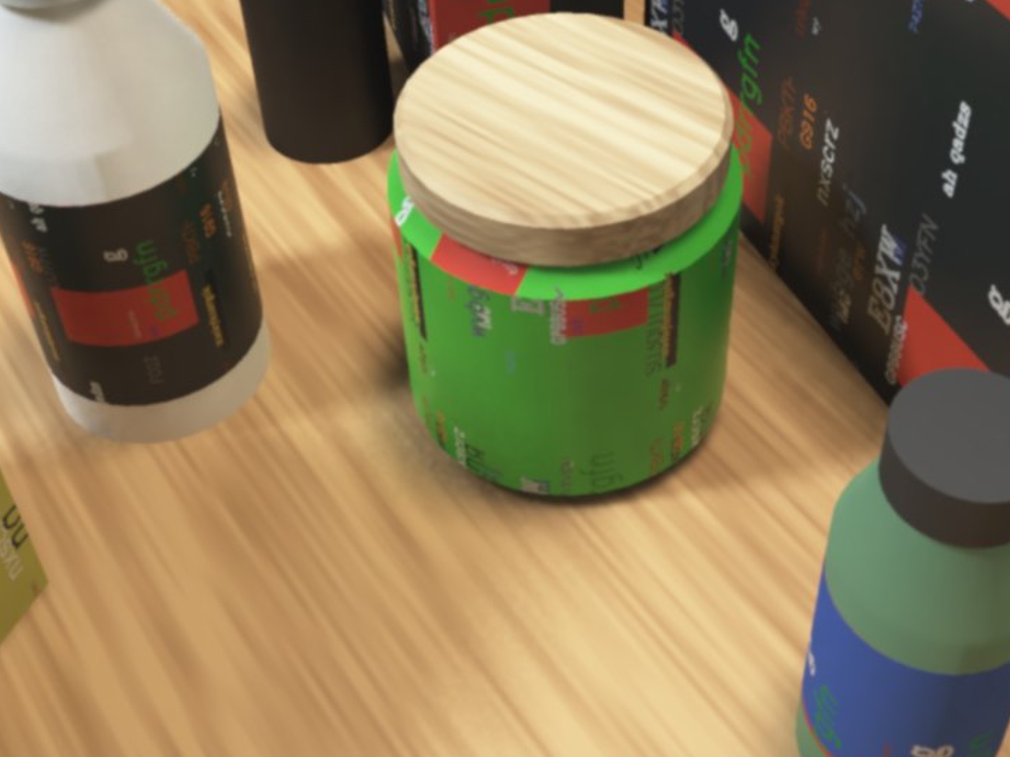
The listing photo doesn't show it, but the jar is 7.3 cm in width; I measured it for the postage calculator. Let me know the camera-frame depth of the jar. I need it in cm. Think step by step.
True size ~ 7.3 cm (your figure)
Edge pixels: (394, 254), (736, 254)
Size in the image = 736 - 394 = 342 px
Focal length ~ 1500 px
Distance from the camera = focal length * true size / size in the image = 1500 * 7.3 / 342 = 32.0 cm
